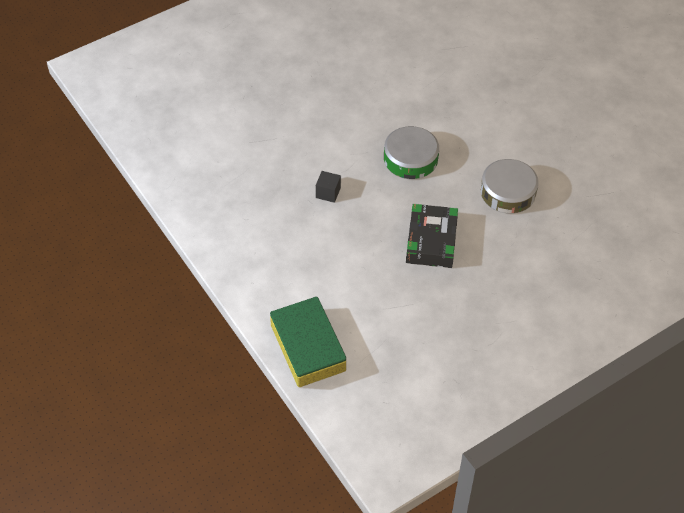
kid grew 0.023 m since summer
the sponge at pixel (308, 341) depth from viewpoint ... 1.71 m
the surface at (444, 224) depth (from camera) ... 1.83 m
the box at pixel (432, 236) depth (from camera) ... 1.82 m
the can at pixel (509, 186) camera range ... 1.87 m
